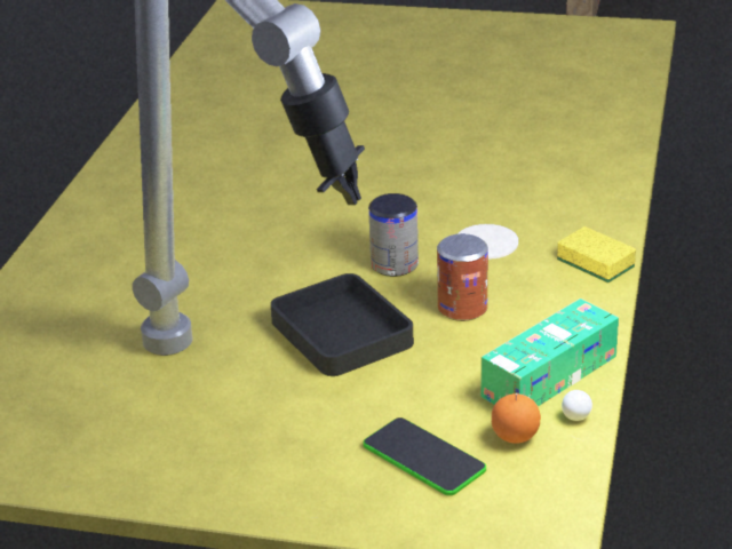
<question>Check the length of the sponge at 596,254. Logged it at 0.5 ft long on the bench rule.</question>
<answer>0.5 ft</answer>
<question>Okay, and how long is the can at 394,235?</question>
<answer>0.6 ft</answer>
